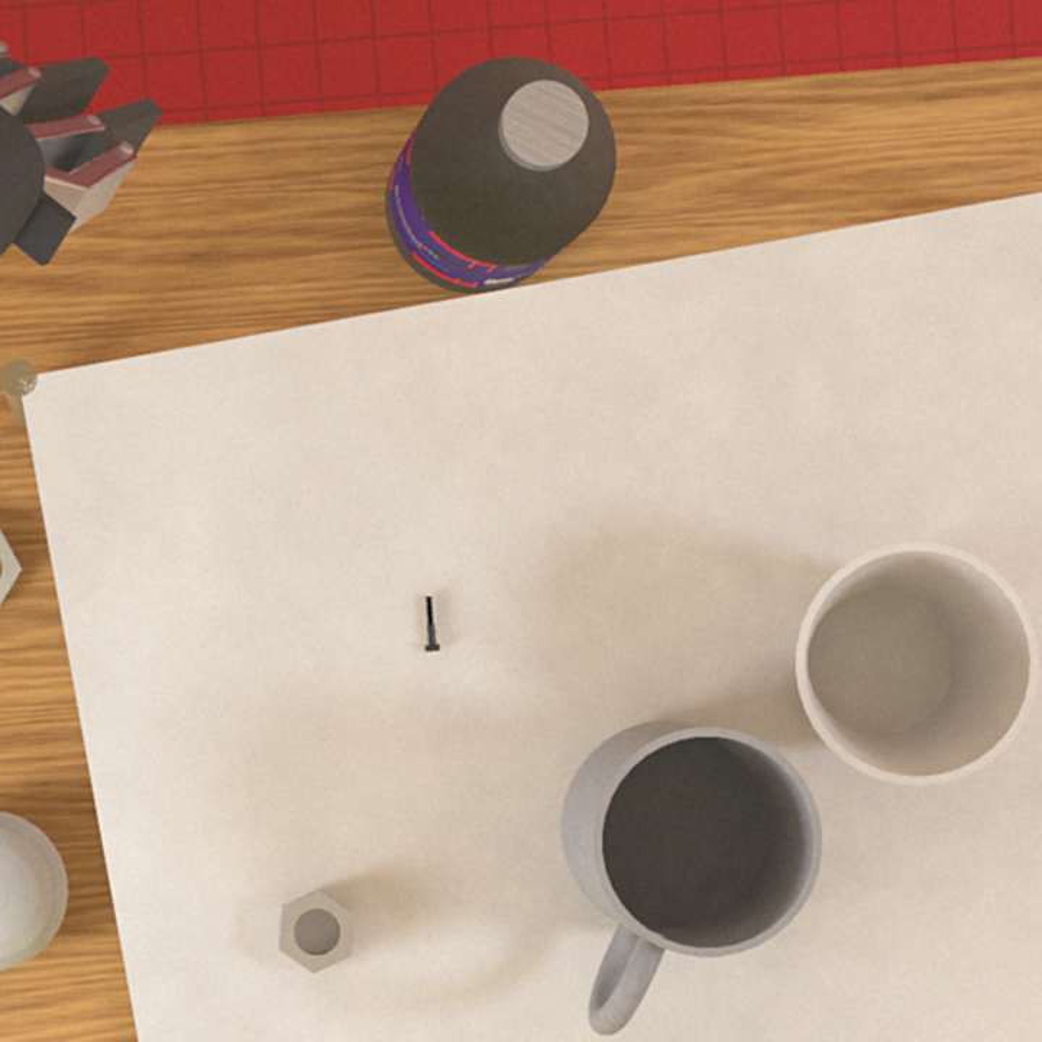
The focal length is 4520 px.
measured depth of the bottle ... 1.65 metres
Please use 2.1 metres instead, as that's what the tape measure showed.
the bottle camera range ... 2.1 metres
